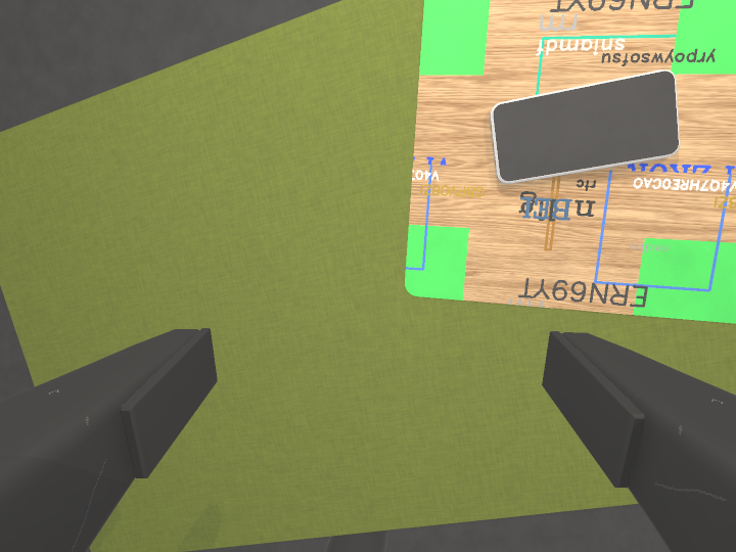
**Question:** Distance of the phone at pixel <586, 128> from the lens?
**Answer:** 0.325 metres, roughly.

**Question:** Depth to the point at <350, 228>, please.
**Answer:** Somewhere near 0.378 metres.

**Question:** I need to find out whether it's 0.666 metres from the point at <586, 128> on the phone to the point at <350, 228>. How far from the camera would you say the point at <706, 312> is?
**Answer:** That's 0.335 metres.

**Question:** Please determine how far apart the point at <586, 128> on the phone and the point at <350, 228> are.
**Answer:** Roughly 0.223 metres in a straight line.

